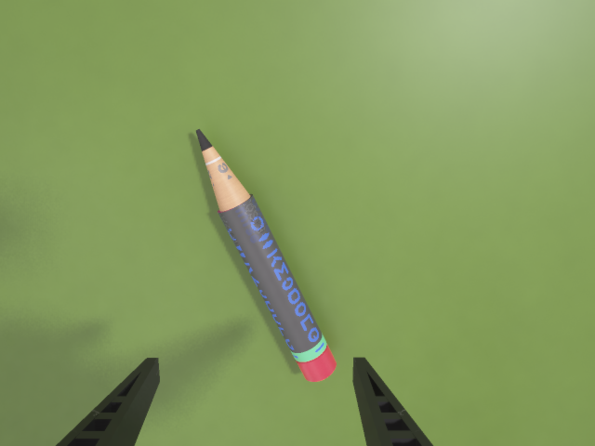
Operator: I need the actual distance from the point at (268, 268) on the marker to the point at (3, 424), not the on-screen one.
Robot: approximately 18.1 cm
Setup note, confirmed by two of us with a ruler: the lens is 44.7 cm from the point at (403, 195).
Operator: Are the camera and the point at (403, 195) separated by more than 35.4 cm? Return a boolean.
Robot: true
